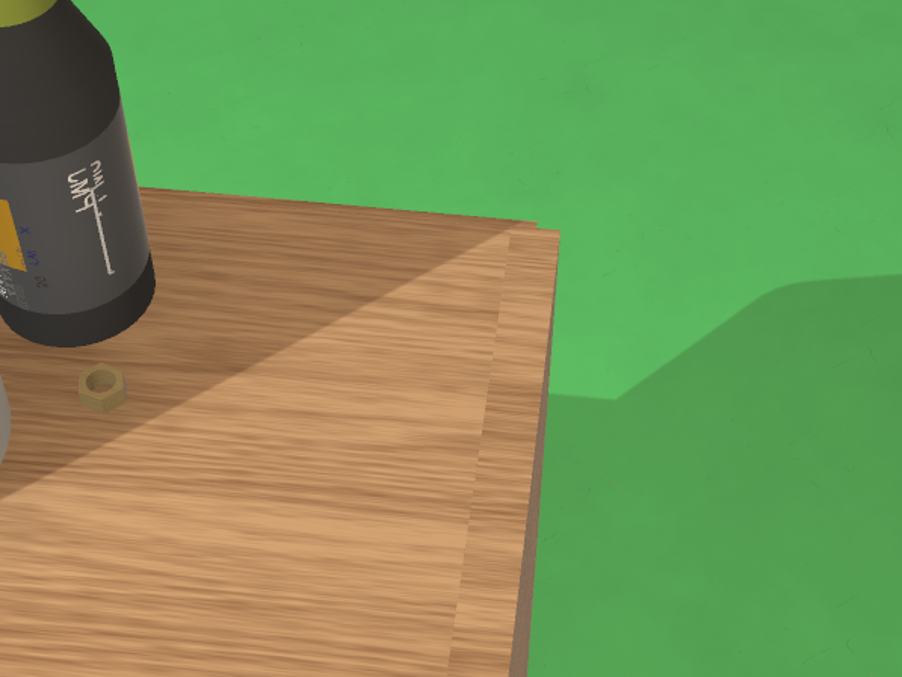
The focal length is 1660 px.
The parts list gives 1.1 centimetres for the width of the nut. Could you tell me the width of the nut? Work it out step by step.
Actual size ≈ 1.1 cm, as given
There's nothing to calculate: the width is 1.1 cm.
